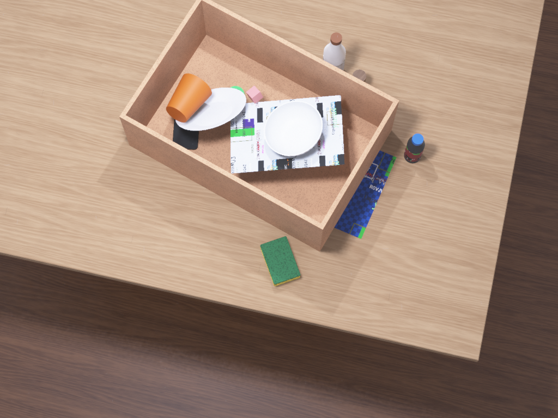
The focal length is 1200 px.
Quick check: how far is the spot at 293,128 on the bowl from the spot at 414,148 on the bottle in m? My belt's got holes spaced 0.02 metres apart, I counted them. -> 0.33
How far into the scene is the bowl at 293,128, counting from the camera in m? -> 3.16
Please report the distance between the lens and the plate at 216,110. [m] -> 3.21
